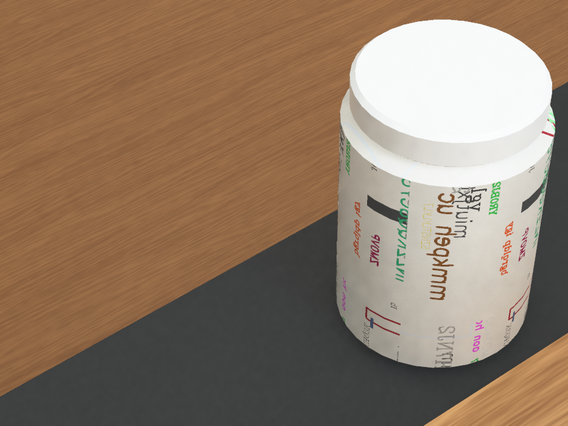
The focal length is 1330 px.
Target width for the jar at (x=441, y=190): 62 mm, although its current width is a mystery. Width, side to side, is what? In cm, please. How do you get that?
Distance ≈ 51.6 cm
Opposite edges: (338, 191), (544, 196)
Size in pixels = √((544 - 338)² + (196 - 191)²) = 206 px
True size = distance × size in pixels / focal length = 51.6 × 206 / 1330 = 8.0 cm
